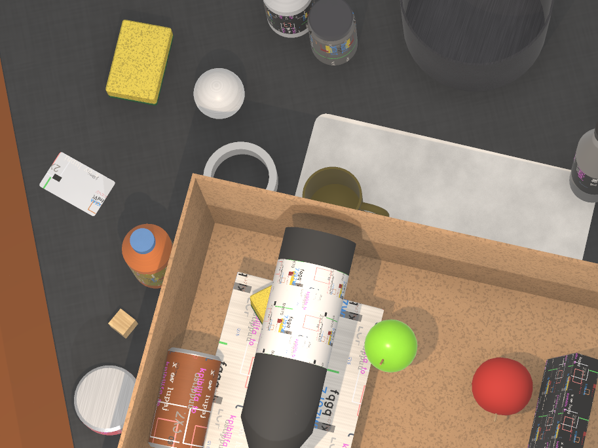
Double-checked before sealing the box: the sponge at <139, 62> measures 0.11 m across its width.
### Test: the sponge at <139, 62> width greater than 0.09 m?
Yes.

